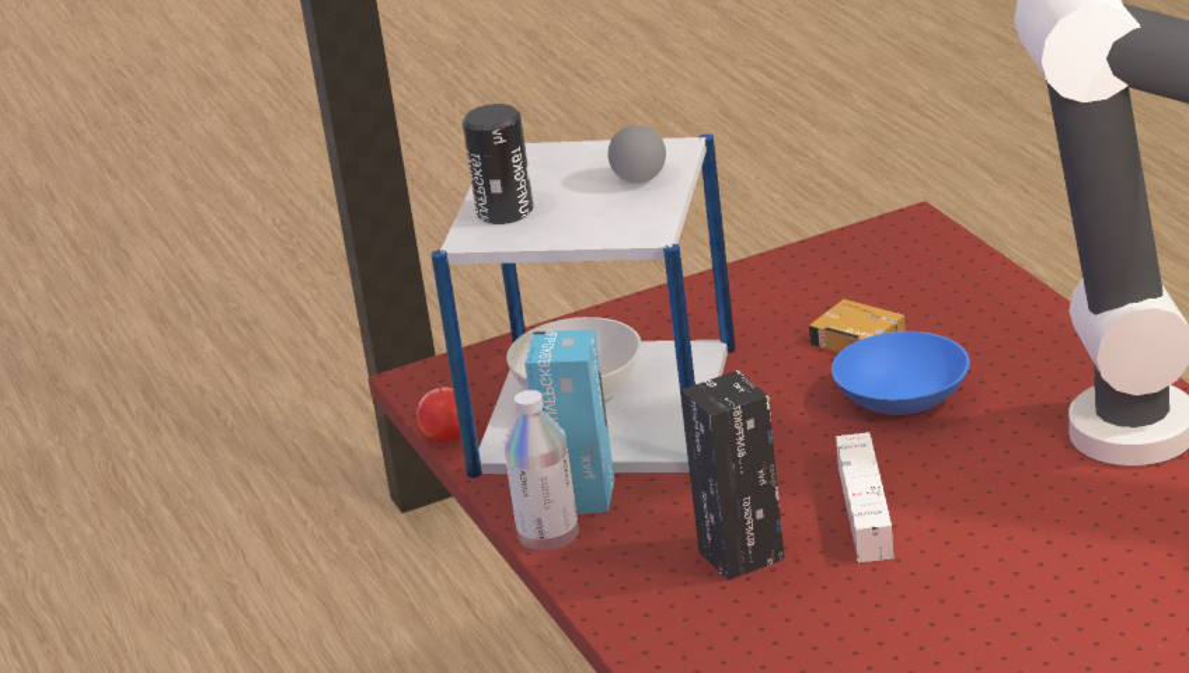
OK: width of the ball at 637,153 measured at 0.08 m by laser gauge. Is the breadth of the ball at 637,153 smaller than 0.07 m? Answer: no
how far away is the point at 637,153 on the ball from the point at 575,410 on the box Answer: 0.38 m
